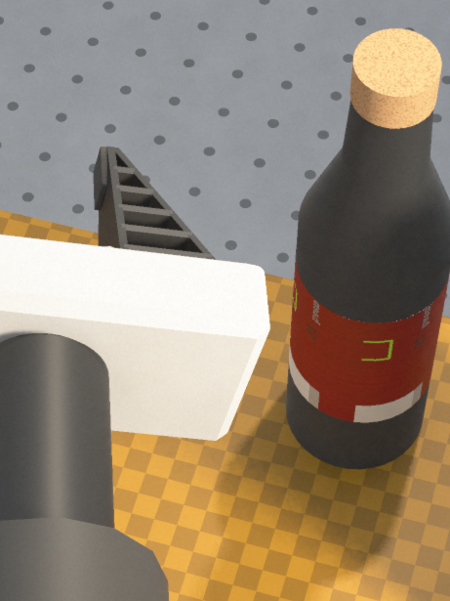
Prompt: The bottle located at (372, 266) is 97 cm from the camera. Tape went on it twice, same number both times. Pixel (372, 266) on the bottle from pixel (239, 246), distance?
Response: 170.1 cm

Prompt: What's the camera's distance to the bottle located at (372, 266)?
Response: 97 cm

